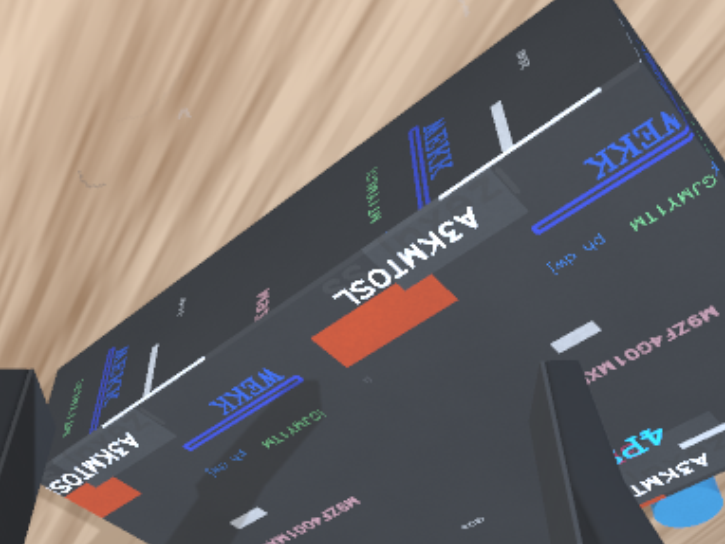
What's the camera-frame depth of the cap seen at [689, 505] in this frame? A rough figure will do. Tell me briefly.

It's roughly 11 inches from the lens.

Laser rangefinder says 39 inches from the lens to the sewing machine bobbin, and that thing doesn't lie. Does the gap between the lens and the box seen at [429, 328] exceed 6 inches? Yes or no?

Yes.

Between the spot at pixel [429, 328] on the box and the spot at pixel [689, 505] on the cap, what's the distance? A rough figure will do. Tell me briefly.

It's about 5 inches.

